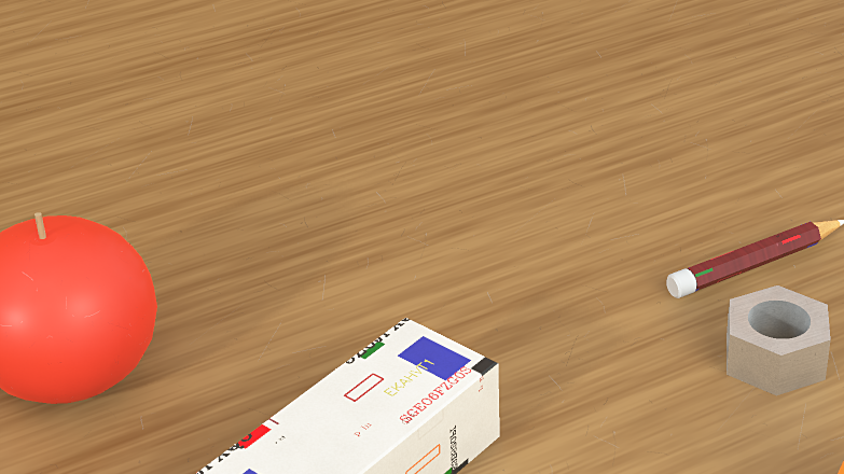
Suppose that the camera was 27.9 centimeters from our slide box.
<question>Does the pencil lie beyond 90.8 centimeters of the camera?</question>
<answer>no</answer>
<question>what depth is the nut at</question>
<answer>approx. 63 centimeters</answer>
